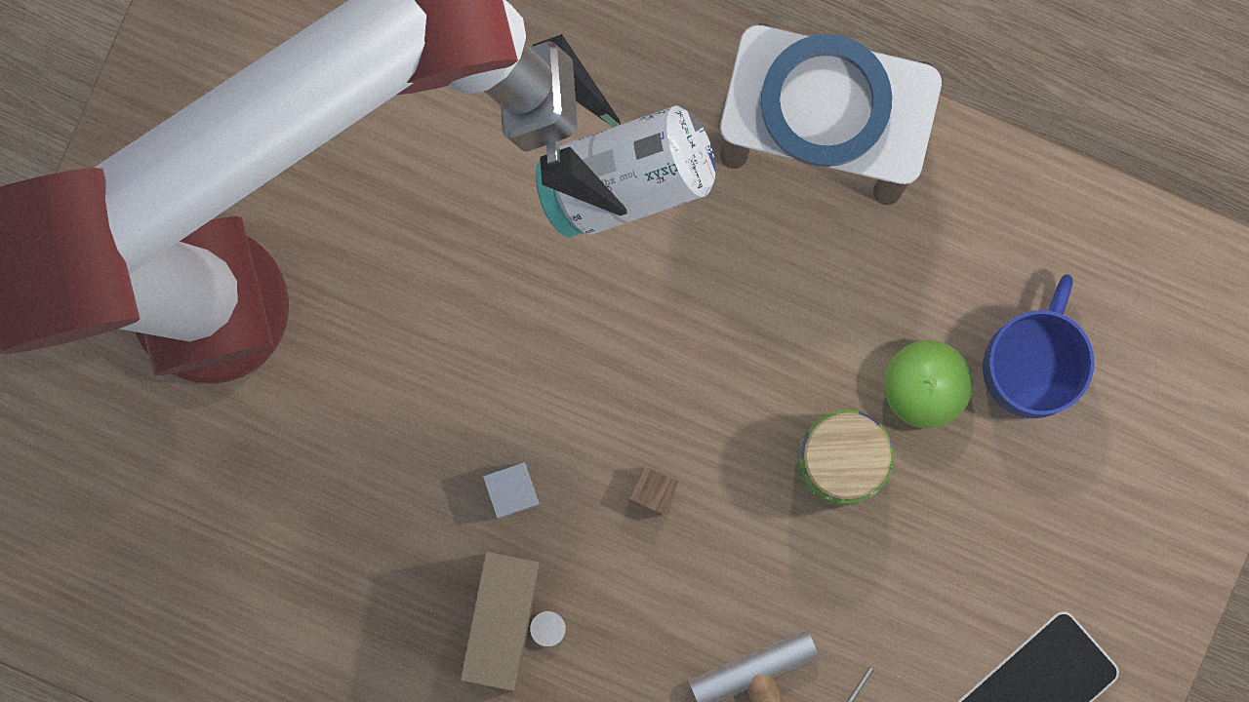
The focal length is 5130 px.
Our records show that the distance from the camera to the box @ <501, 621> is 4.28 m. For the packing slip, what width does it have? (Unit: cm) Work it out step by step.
Distance = 428.0 cm (from the question)
Edges: (473, 616), (527, 626)
Span in pixels = sqrt((527 - 473)^2 + (626 - 616)^2) = 55 px
Physical span = distance * span in pixels / focal length = 428.0 * 55 / 5130 = 4.6 cm
